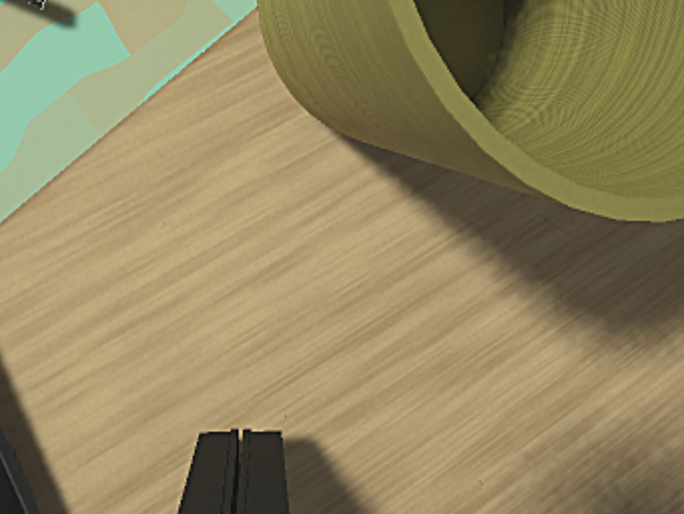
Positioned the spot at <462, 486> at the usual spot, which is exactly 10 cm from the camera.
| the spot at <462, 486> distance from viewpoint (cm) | 10 |
